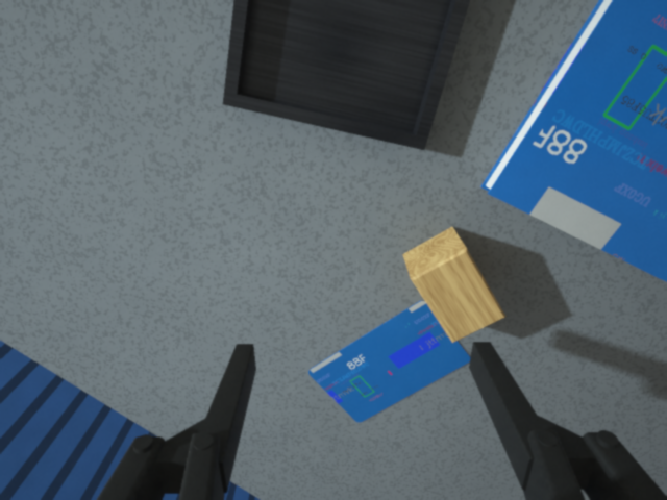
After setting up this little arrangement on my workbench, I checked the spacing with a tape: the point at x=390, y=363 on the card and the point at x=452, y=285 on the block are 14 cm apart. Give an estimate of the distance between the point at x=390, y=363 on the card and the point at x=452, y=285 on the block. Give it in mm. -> 140 millimetres
